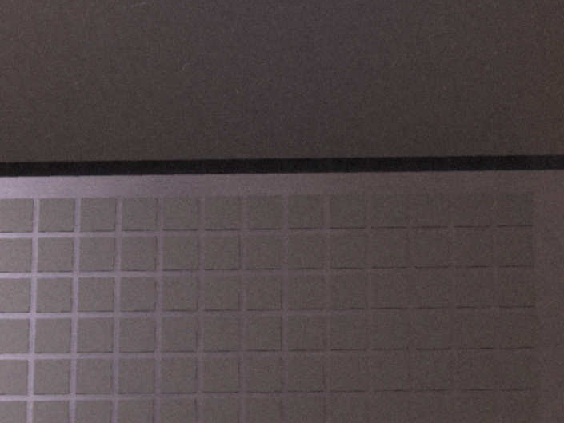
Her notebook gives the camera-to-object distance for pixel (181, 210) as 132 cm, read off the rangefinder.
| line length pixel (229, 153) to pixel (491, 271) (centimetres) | 16 |
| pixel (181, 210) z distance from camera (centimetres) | 132 |
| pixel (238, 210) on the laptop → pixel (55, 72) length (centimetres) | 13 |
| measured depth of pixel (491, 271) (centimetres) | 130 |
